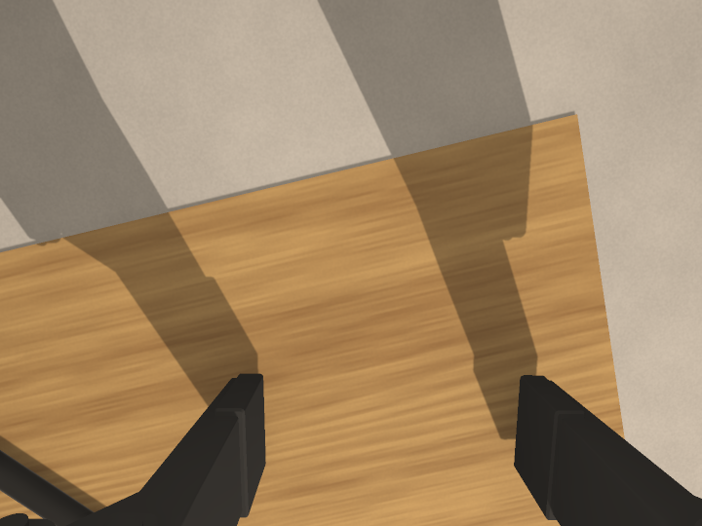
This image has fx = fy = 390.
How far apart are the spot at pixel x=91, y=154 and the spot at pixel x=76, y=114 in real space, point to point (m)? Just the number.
0.01
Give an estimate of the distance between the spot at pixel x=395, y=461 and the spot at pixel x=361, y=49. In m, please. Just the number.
0.108
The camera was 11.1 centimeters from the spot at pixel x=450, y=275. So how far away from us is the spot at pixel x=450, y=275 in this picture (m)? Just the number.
0.111
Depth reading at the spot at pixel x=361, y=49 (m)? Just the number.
0.103
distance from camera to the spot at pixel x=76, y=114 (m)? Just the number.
0.105
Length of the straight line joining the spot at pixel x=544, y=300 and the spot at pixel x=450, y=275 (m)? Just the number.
0.028
